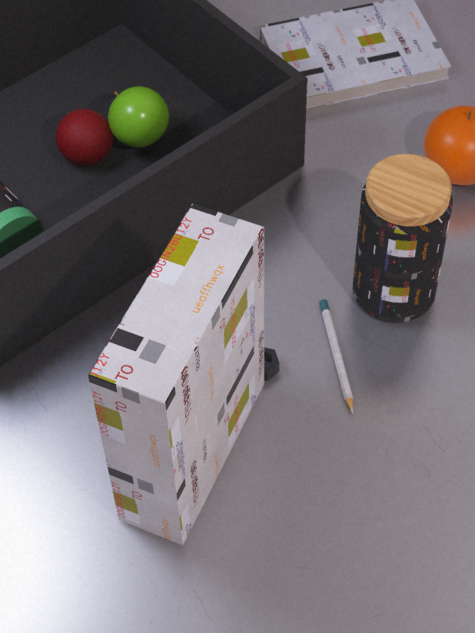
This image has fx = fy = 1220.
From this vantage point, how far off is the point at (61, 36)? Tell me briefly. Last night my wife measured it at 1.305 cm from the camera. It looks closer to 1.305 metres, so I'd double-check that 1.305 cm.
